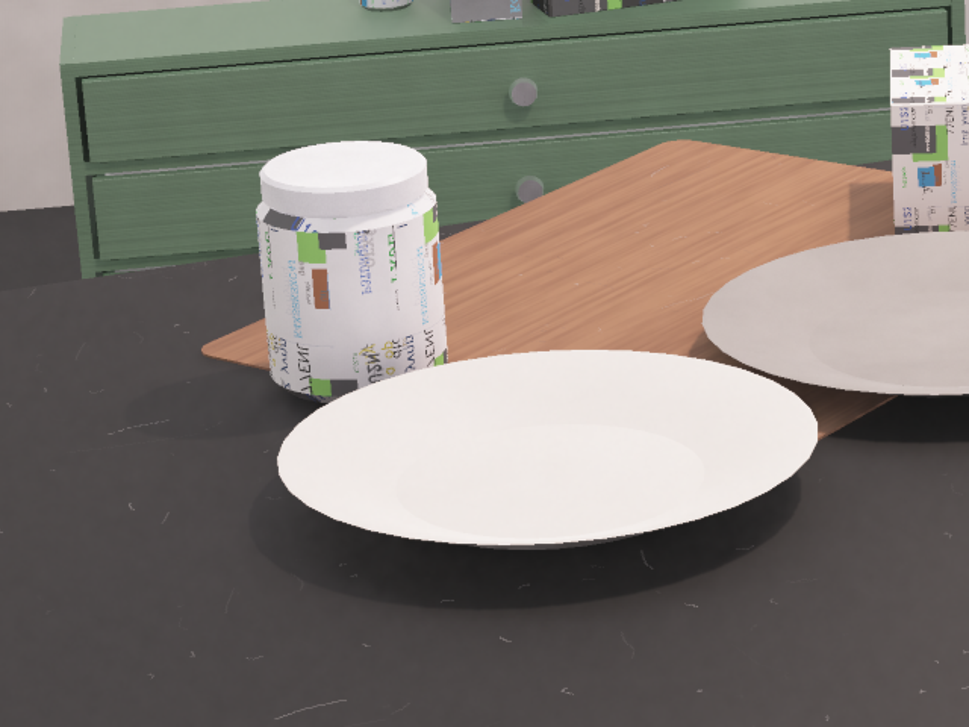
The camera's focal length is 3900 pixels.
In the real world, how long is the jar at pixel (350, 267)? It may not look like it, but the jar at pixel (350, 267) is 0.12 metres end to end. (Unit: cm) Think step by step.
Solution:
Physical span = 12.0 cm (your figure)
No estimate is needed, so the answer is 12.0 cm.
